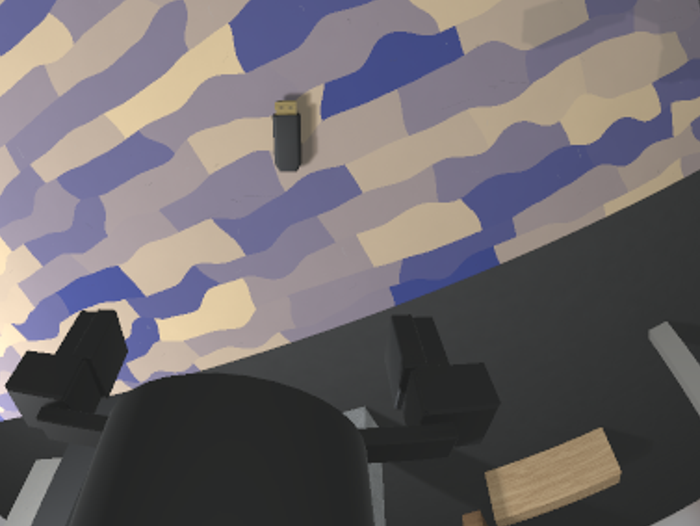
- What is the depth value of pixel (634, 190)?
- Maybe 12.5 inches.
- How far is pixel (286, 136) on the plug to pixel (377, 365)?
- 50.5 inches or so.
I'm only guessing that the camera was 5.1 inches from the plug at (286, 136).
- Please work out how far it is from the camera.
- Approximately 11 inches.
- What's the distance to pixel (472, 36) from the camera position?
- 10 inches.
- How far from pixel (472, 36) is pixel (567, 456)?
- Around 82.8 inches, point to point.
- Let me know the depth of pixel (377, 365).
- I'd estimate 58.2 inches.
